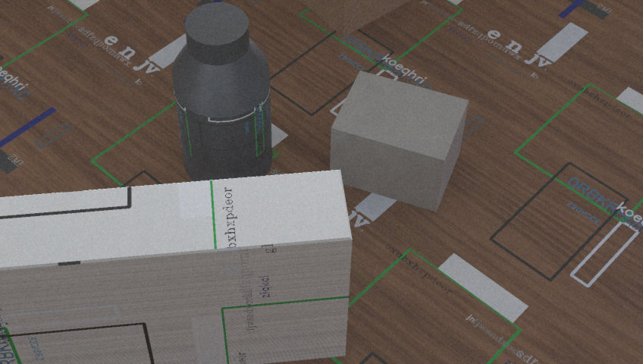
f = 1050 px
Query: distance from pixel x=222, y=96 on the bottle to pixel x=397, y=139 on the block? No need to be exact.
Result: The distance from pixel x=222, y=96 on the bottle to pixel x=397, y=139 on the block is 9 centimeters.
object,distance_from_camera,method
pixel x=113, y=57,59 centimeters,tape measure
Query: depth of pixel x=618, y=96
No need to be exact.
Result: The camera is separated from pixel x=618, y=96 by 58 centimeters.
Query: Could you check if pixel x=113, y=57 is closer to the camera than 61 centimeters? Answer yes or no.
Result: yes
